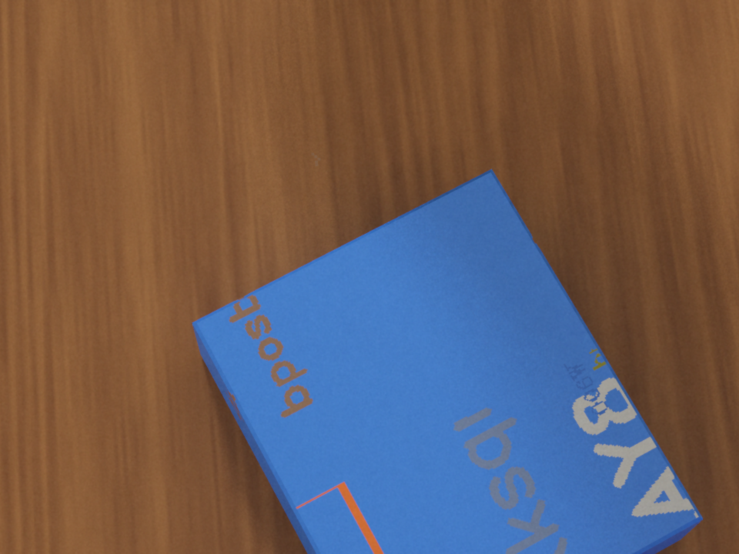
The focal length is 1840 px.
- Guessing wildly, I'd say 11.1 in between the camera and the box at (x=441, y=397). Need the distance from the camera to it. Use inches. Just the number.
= 15.2
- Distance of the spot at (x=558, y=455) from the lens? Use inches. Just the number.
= 15.1
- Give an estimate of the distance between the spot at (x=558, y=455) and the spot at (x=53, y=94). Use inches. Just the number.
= 5.9
